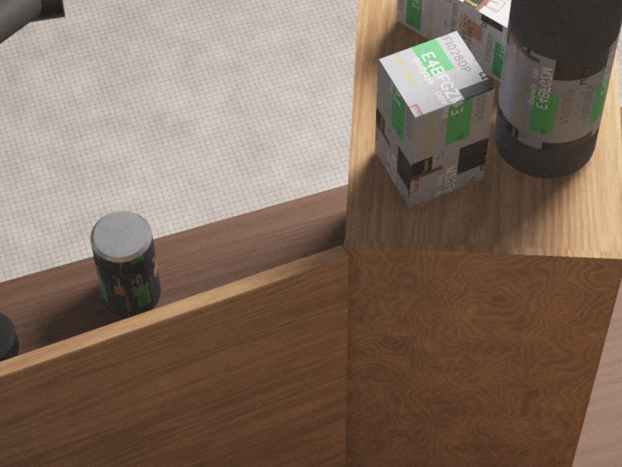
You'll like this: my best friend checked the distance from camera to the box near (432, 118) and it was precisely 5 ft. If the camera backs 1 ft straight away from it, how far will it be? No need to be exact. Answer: 6 ft
